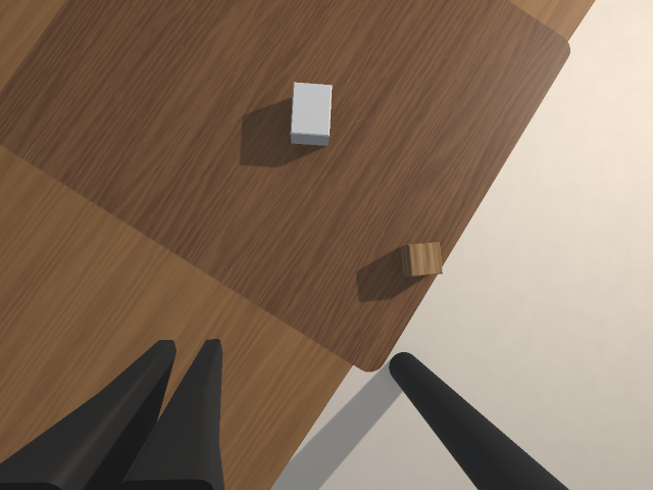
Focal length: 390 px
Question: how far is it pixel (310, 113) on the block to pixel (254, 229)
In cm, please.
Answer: Approx. 11.6 cm

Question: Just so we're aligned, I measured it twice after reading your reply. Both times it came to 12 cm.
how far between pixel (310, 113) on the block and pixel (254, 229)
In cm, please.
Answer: 12 cm

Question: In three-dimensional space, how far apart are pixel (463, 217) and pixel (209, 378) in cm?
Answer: Approx. 34.8 cm

